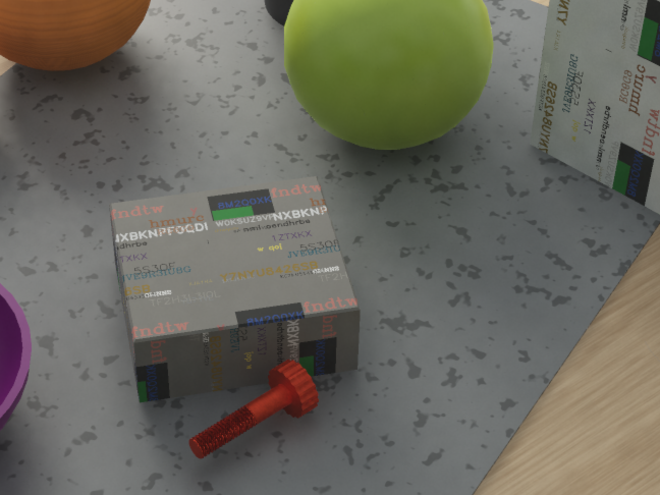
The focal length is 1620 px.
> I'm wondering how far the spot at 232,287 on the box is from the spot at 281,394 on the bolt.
4.1 cm
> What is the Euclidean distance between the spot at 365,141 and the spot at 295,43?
4.7 cm
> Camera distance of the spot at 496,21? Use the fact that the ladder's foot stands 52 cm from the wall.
72.8 cm
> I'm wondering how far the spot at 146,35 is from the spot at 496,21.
15.7 cm
